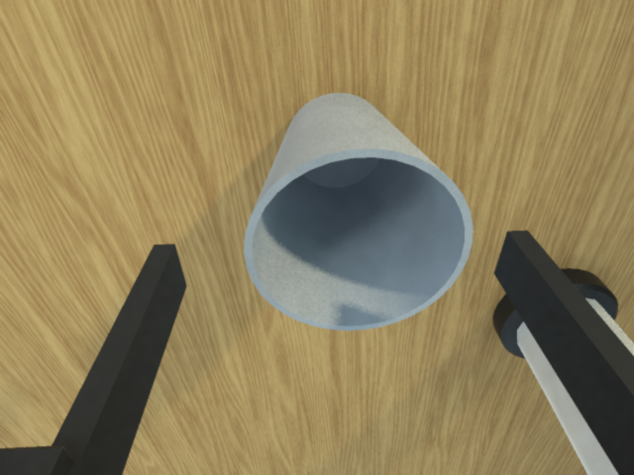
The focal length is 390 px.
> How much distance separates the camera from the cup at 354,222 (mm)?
224
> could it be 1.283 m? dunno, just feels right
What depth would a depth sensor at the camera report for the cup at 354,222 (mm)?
224
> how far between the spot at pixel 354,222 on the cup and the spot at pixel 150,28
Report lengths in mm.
144
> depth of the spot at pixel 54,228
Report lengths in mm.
264
